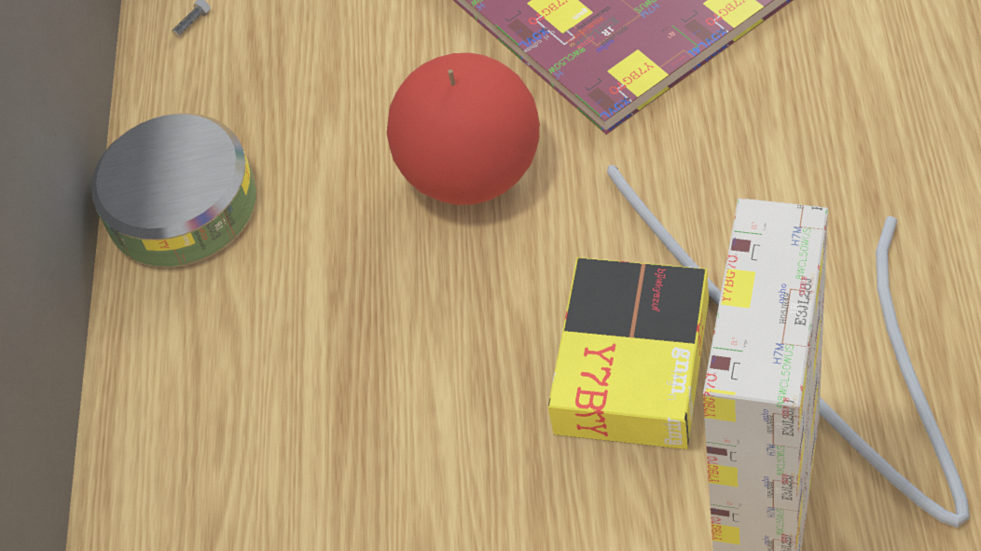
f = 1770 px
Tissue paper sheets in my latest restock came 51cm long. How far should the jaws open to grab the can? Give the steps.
Distance ≈ 94.6 cm
Opposite edges: (101, 219), (247, 161)
Span in pixels = √((247 − 101)² + (219 − 161)²) = 157 px
Actual span = distance × span in pixels / focal length = 94.6 × 157 / 1770 = 8.4 cm
